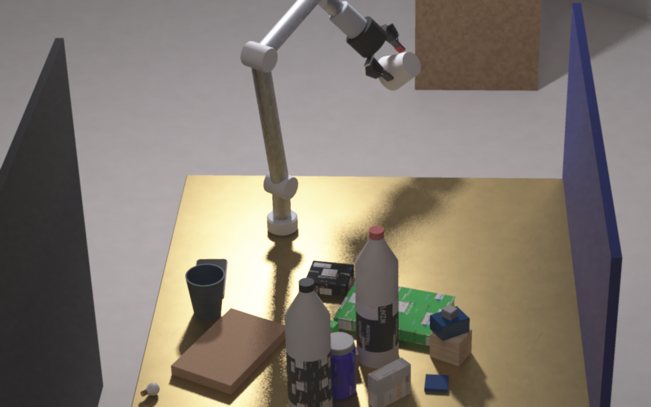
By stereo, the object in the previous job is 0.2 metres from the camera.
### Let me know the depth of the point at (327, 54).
6.25 metres.

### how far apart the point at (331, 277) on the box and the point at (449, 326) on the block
0.37 metres.

